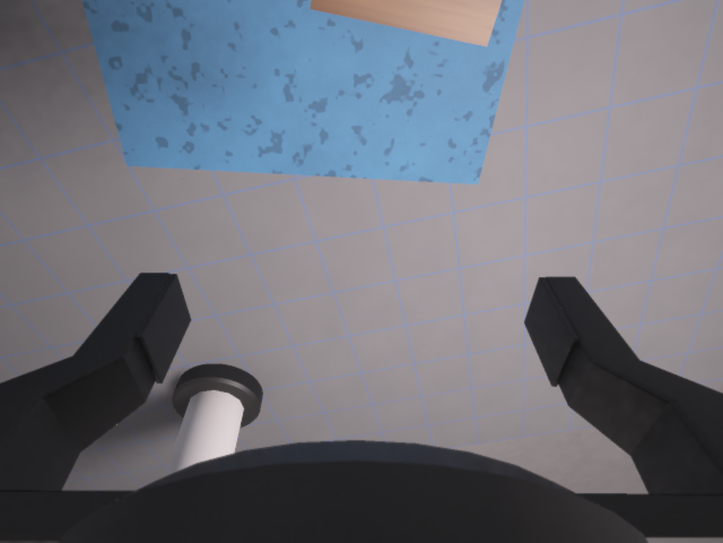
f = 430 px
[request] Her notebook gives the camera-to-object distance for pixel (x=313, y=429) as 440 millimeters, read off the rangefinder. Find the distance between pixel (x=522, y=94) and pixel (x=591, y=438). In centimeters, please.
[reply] The distance from pixel (x=522, y=94) to pixel (x=591, y=438) is 175.7 centimeters.
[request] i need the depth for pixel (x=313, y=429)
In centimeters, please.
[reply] Pixel (x=313, y=429) is at a depth of 44 centimeters.
